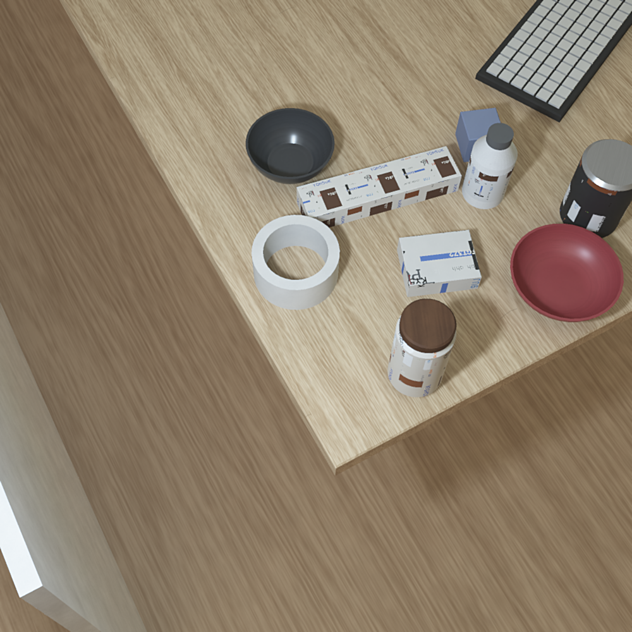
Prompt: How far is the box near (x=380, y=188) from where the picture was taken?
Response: Roughly 110.6 cm.

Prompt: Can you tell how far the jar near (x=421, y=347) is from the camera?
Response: Roughly 90.3 cm.

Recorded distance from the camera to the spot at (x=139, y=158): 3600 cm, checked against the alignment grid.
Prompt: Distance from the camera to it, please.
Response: About 204.9 cm, going by the photo. Is 3600 cm a typo?

